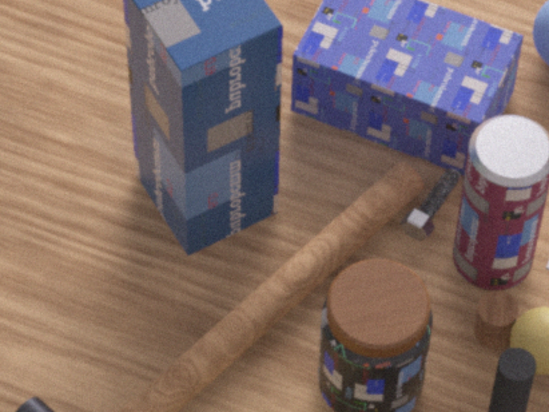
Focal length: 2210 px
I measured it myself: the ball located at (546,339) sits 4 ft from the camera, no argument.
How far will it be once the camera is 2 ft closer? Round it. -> 2 ft.
